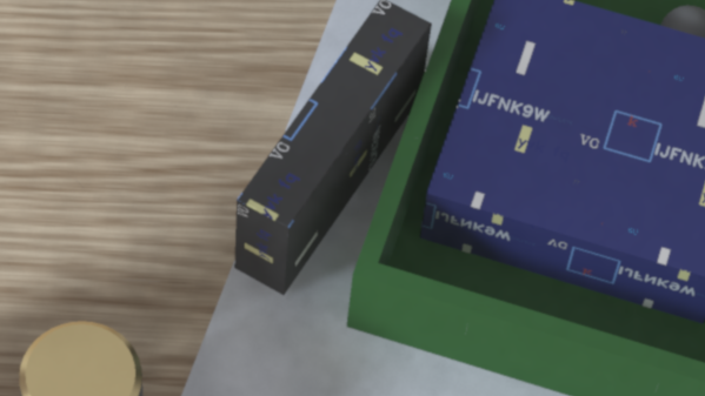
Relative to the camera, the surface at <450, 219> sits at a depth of 5.5 ft.
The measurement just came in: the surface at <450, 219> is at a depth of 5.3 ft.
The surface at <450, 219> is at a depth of 5.3 ft.
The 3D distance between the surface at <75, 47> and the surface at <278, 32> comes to 0.4 ft.
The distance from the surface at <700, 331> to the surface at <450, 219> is 0.6 ft.
